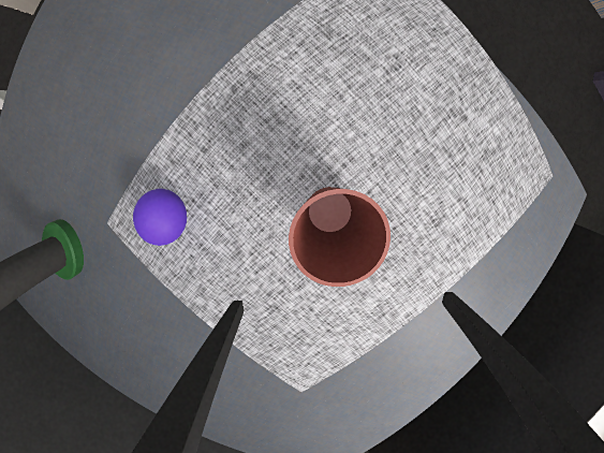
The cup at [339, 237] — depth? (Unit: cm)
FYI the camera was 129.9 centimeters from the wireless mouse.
24.3
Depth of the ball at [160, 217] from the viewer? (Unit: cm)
21.1
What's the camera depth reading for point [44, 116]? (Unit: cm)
22.9
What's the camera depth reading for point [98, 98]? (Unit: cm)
22.7
